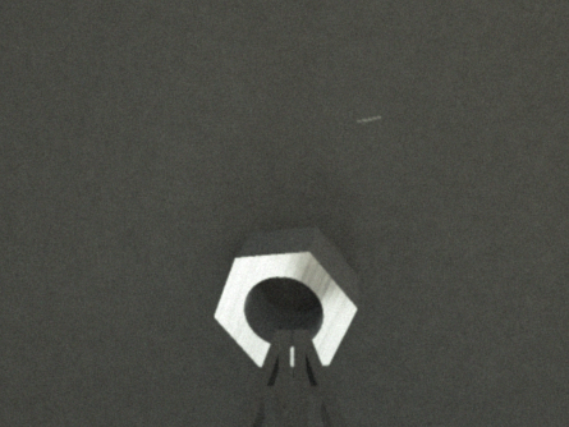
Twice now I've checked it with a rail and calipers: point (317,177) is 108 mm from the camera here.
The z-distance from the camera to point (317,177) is 108 mm.
